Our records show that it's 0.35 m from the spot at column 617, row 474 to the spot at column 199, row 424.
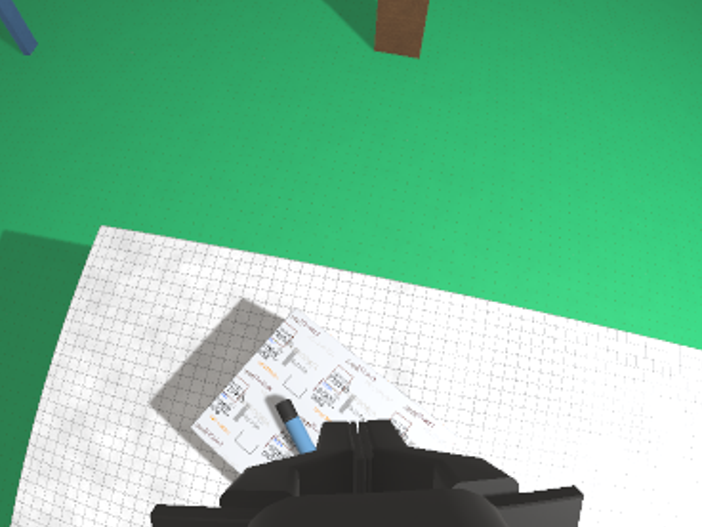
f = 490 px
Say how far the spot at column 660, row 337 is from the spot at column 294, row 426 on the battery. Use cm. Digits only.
117.9
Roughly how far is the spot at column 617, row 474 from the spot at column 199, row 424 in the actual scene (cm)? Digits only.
35
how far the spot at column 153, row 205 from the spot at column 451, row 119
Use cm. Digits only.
85.5
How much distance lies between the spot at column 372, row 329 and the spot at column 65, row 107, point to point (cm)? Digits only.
146.8
